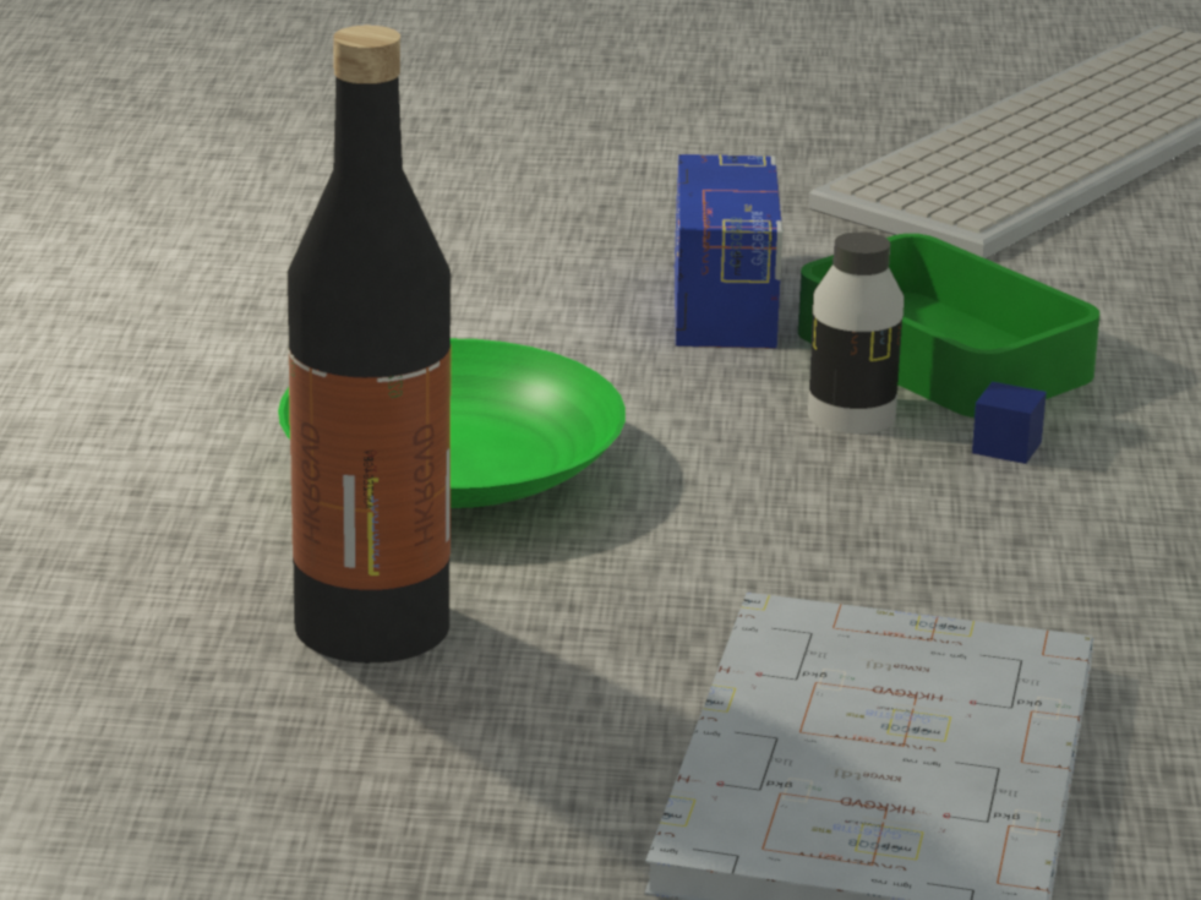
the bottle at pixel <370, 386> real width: 0.07 m
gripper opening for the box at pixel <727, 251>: 0.06 m
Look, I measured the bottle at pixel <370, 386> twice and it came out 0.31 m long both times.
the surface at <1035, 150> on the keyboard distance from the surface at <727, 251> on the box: 0.36 m
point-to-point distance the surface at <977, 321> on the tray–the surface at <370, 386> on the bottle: 0.55 m
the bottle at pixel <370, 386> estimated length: 0.31 m
